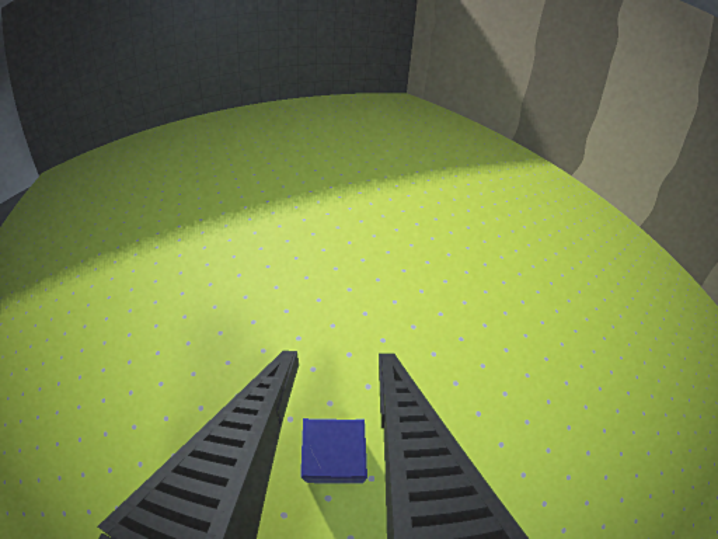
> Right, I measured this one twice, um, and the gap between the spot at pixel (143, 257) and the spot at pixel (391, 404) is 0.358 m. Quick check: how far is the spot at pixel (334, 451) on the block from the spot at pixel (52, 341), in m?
0.337 m
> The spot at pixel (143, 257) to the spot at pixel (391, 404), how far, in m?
0.358 m
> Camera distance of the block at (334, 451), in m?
0.153 m
